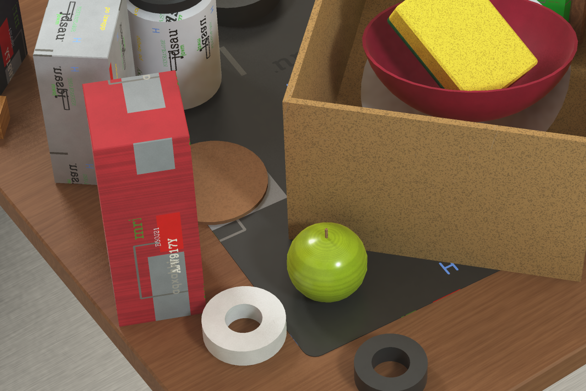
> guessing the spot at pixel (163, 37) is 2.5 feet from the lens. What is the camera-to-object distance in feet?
Around 5.7 feet
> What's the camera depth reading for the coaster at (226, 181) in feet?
Around 5.7 feet
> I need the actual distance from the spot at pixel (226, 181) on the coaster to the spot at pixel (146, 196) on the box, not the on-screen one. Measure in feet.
Around 0.7 feet
